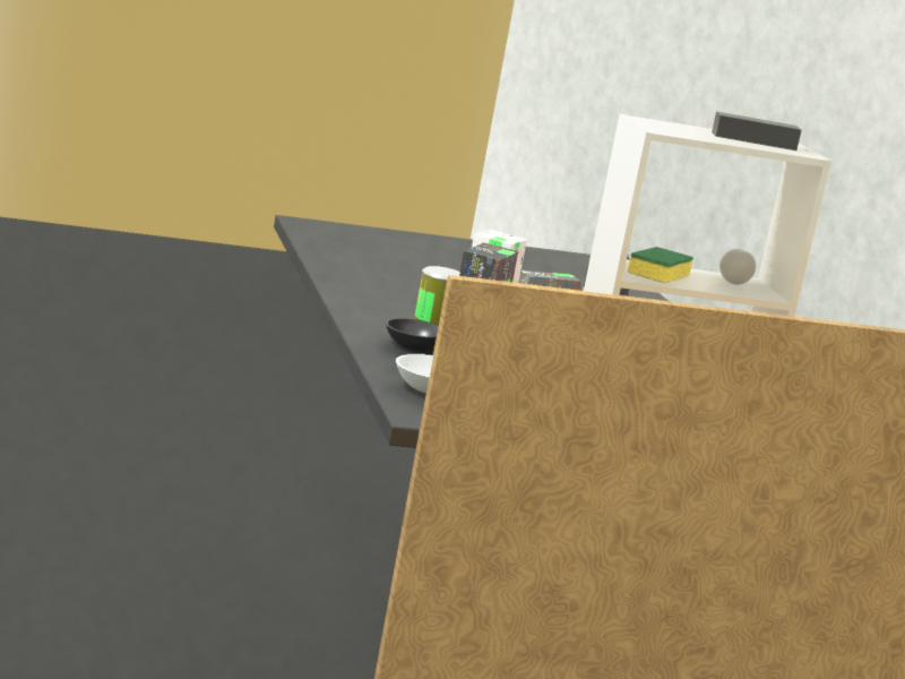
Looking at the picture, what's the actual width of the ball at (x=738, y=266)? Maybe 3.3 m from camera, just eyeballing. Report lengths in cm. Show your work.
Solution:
Distance from the camera ≈ 275.1 cm
Edges: (720, 265), (755, 265)
Size in the image = 755 - 720 = 35 px
Focal length ≈ 1770 px
Physical size = distance from the camera * size in the image / focal length = 275.1 * 35 / 1770 = 5.4 cm
